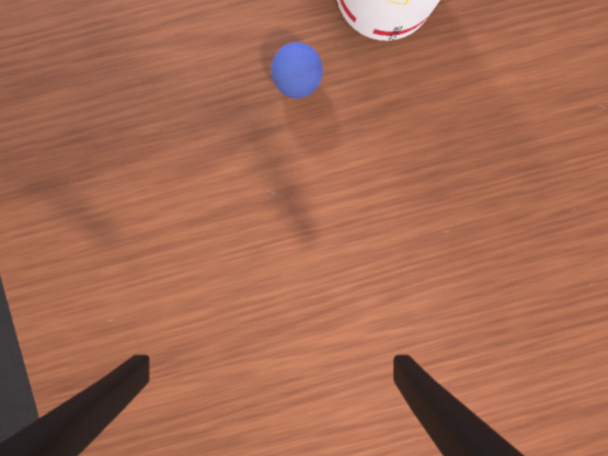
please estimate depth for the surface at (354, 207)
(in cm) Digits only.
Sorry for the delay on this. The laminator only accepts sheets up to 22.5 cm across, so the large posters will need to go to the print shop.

25.4

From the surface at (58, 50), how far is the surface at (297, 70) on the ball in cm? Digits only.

18.1

